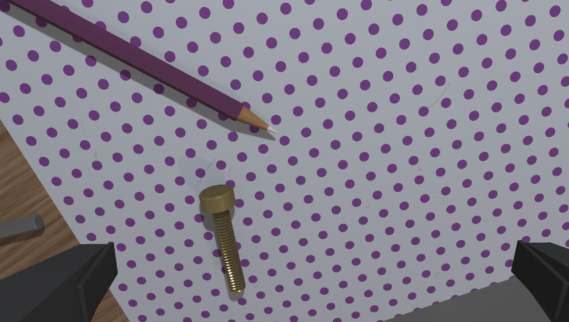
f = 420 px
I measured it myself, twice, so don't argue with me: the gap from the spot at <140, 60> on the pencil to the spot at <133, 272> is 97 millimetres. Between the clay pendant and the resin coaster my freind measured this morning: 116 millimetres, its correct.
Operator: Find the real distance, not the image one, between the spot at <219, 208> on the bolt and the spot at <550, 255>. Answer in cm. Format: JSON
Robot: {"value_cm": 11.6}
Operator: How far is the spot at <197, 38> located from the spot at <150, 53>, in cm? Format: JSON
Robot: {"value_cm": 1.9}
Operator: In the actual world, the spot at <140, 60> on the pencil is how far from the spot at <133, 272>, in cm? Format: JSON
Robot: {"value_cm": 9.7}
